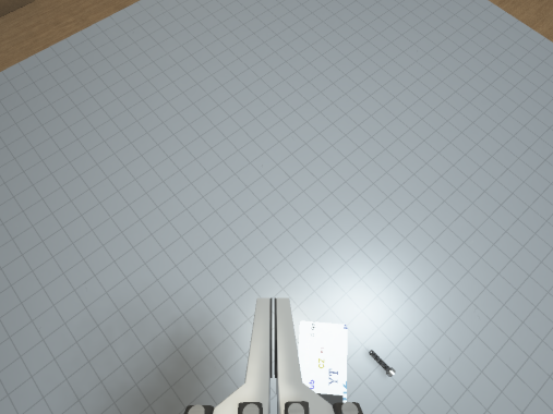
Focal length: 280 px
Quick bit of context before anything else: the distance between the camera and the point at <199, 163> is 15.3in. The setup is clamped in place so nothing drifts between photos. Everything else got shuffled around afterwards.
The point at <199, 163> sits 15.3in from the camera.
